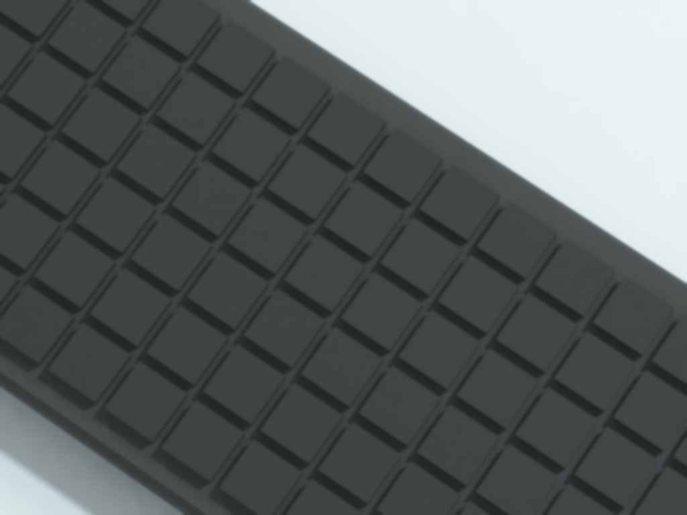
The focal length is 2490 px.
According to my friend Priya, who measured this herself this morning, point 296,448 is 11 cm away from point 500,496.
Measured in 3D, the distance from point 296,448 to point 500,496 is 11 cm.
